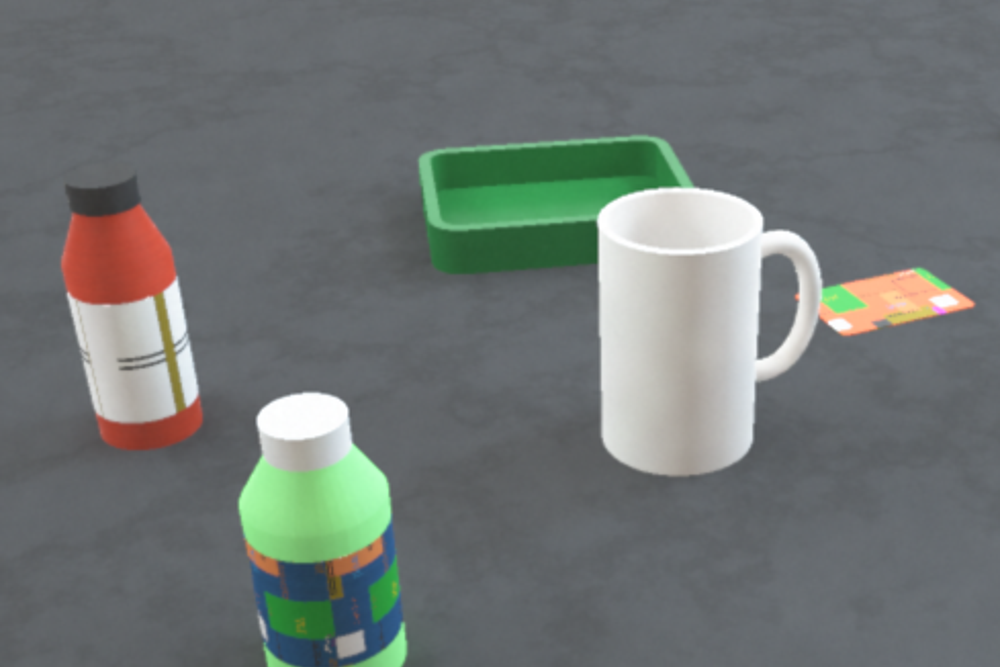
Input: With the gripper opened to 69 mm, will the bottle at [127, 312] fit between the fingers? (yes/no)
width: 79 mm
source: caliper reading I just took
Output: no
